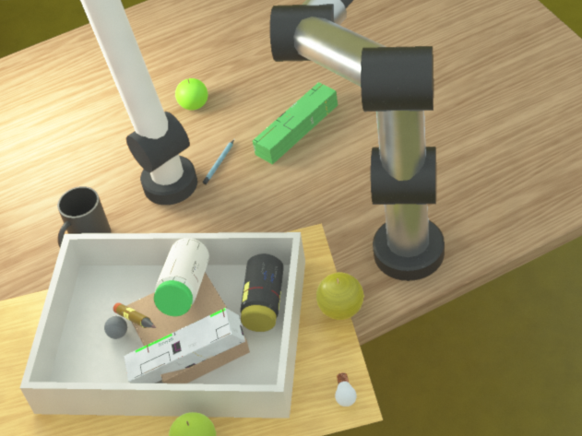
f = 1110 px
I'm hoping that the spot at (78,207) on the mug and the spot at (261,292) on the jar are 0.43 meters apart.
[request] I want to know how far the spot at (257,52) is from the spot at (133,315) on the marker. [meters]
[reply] About 0.71 meters
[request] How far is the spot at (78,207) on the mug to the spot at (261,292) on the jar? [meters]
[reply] About 0.4 meters
